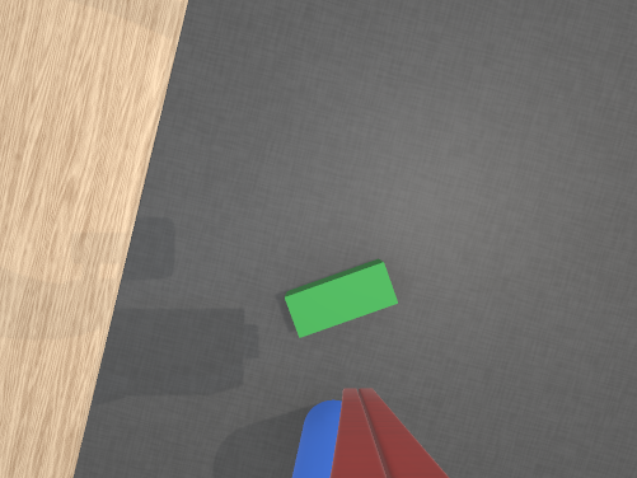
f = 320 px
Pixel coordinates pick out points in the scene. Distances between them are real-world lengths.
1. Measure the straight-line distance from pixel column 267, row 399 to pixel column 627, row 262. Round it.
0.29 meters
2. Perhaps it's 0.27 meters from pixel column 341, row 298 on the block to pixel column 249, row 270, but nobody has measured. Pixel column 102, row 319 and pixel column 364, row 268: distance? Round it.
0.9 meters
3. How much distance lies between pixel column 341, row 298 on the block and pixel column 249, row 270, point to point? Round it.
0.07 meters
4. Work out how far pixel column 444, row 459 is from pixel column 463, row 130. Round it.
0.25 meters
